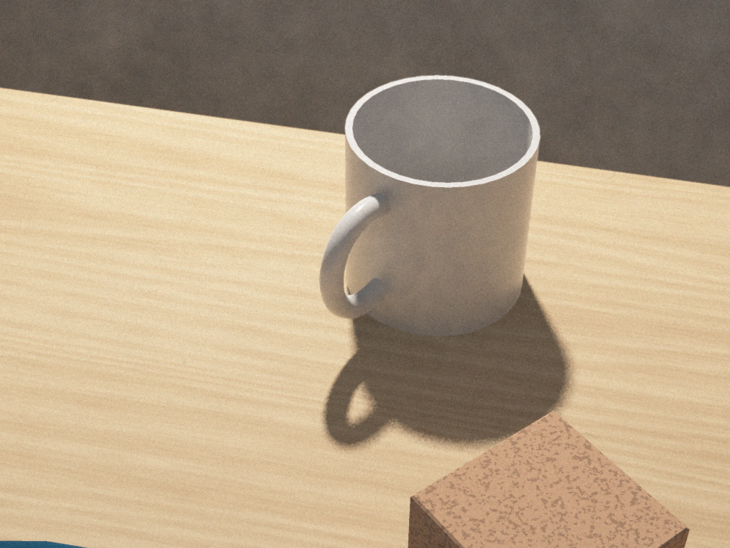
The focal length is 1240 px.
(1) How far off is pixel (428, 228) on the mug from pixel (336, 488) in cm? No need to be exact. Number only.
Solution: 11
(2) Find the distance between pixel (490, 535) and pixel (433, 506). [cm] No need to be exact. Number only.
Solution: 2
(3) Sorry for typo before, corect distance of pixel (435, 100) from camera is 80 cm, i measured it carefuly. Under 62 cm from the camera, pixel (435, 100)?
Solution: No.
